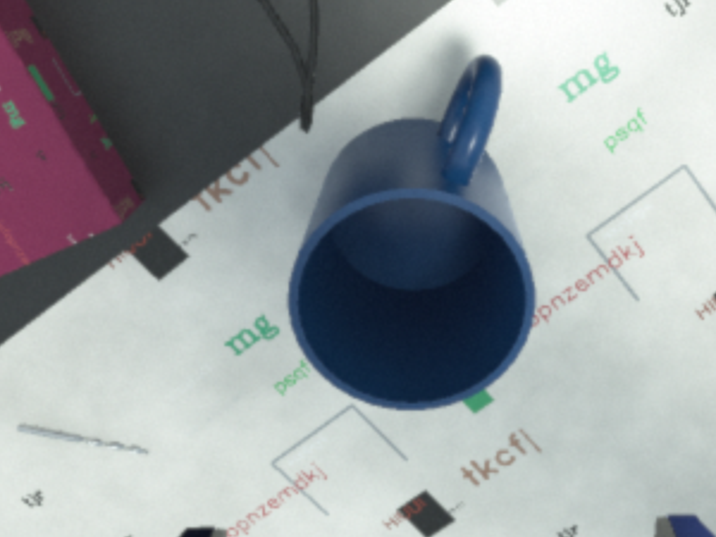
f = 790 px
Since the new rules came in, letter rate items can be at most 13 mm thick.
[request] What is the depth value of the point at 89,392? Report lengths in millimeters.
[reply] 373
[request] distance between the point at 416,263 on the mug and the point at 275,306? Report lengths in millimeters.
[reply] 64
